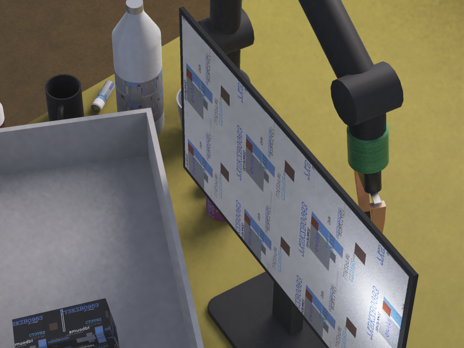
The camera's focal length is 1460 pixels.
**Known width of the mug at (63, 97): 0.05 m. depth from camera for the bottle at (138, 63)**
about 1.95 m

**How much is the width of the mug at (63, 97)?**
0.05 m

